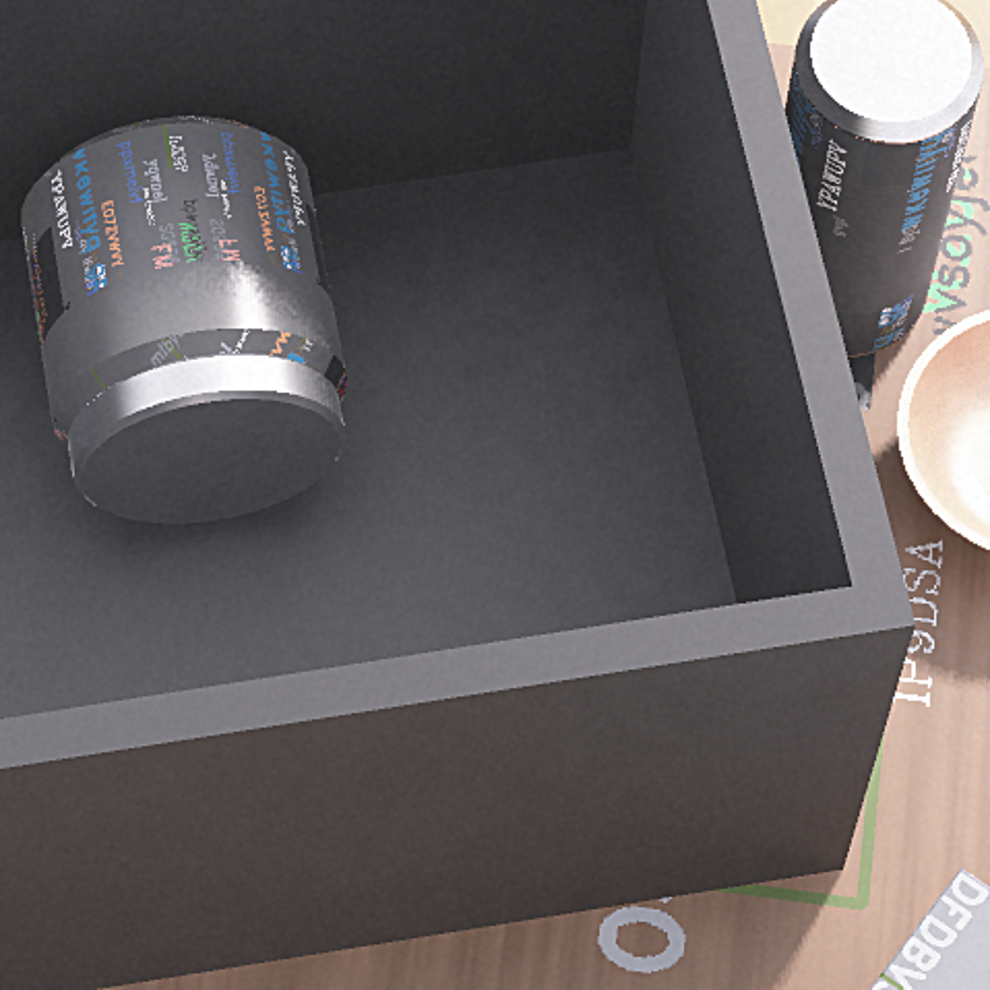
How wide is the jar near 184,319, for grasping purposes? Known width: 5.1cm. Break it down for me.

Physical size ≈ 5.1 cm (given)
No estimate is needed, so the answer is 5.1 cm.
